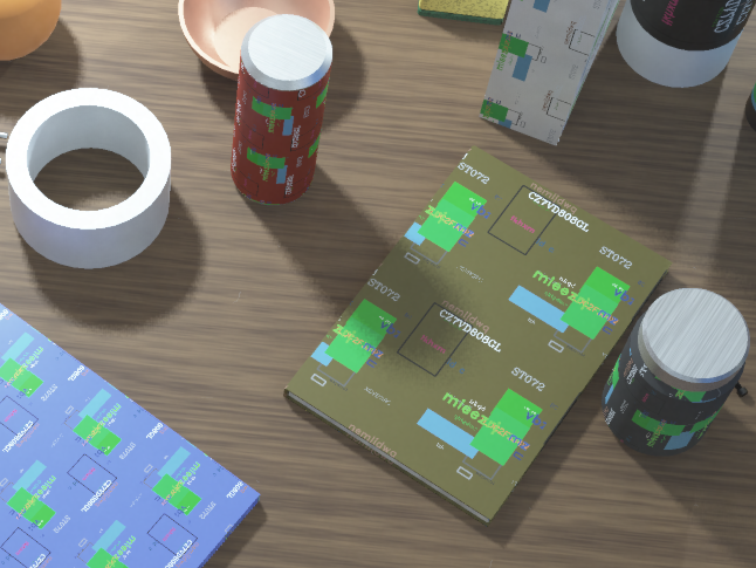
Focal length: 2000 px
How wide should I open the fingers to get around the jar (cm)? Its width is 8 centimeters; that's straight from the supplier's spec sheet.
8 centimeters
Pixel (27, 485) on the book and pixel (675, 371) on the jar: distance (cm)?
~47.9 centimeters
